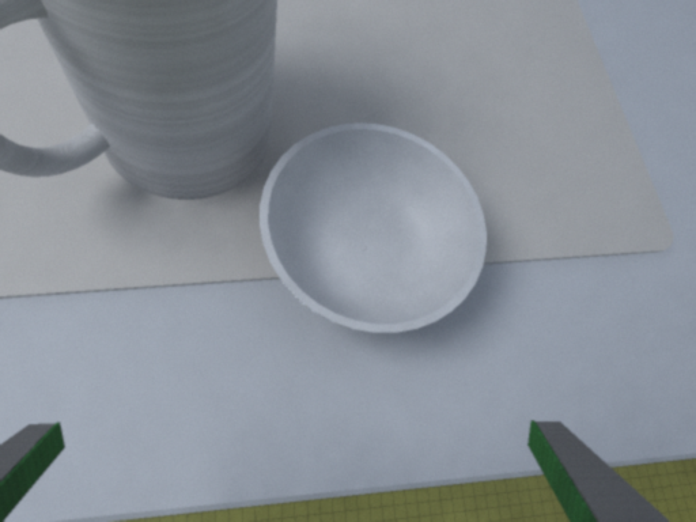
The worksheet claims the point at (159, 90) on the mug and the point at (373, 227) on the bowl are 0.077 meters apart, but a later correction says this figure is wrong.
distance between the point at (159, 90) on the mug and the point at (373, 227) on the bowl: 0.1 meters.
